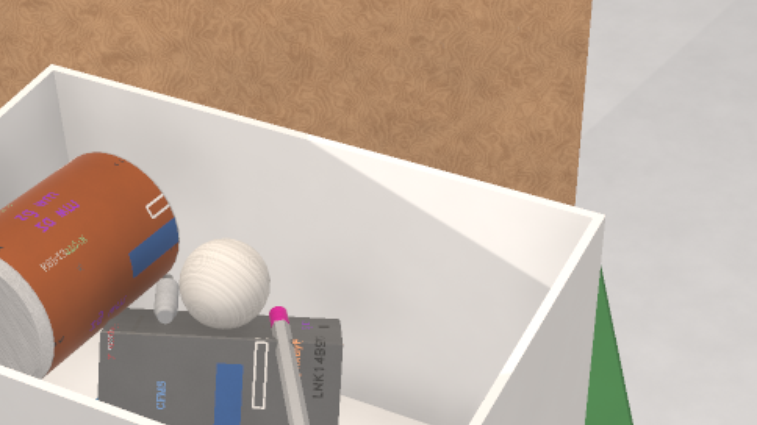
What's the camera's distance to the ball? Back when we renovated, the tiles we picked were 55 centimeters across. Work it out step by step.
True size ≈ 4.1 cm
Endpoints: (180, 284), (269, 284)
Apparent size = 269 - 180 = 89 px
Focal length ≈ 1600 px
Depth = focal length × true size / apparent size = 1600 × 4.1 / 89 = 73.7 cm
